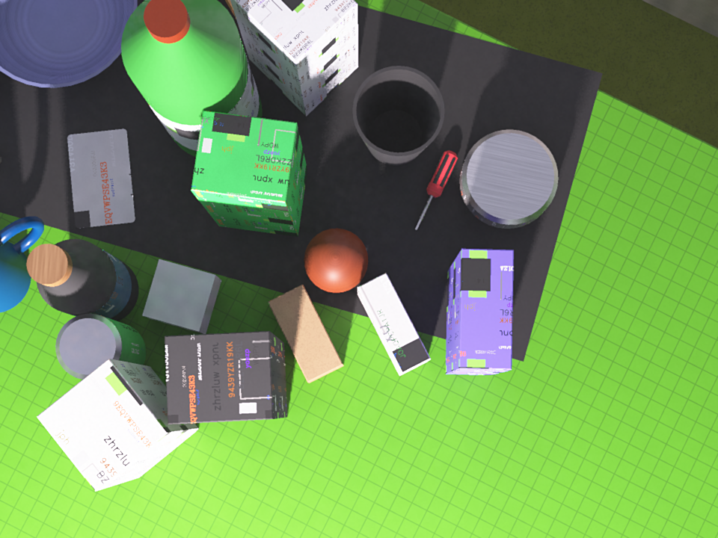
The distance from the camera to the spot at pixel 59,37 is 1257mm.
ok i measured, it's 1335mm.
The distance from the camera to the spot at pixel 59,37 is 1335mm.
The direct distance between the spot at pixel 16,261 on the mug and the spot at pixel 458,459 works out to 449mm.
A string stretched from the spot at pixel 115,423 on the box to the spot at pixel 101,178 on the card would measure 320mm.
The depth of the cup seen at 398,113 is 1327mm.
